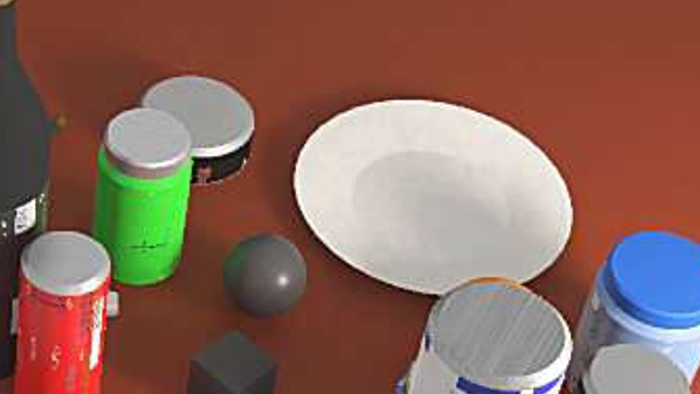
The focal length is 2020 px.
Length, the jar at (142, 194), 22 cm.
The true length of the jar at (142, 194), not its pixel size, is 22 cm.
